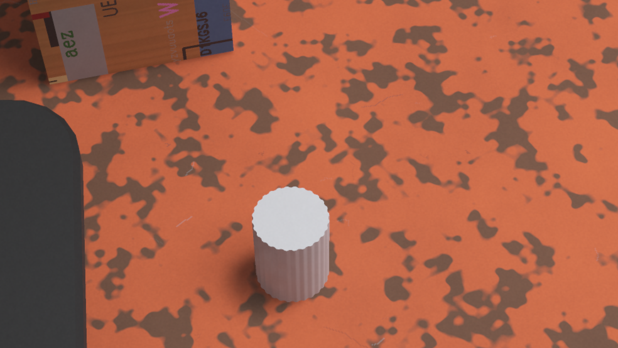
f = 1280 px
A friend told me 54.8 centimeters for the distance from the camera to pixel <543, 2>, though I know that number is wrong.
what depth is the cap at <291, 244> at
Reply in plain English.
Depth: 35.3 centimeters.
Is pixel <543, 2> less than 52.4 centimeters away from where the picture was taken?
yes
